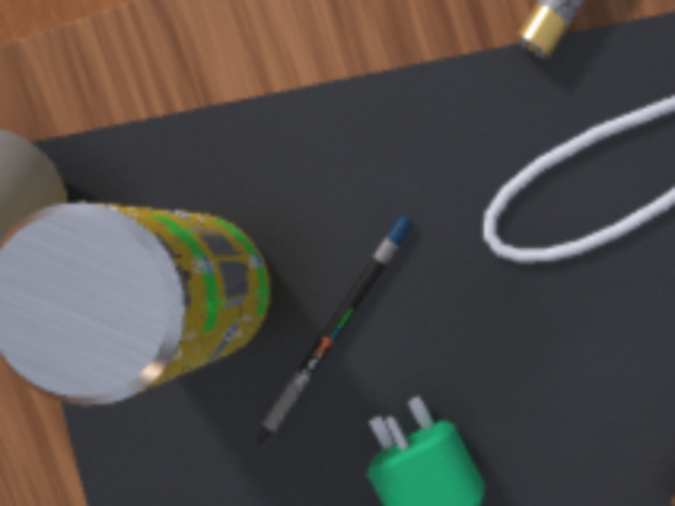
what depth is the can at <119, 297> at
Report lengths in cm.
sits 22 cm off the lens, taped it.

Depth: 22 cm.

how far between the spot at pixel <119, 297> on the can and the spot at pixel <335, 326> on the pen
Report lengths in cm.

It comes to 9.3 cm.

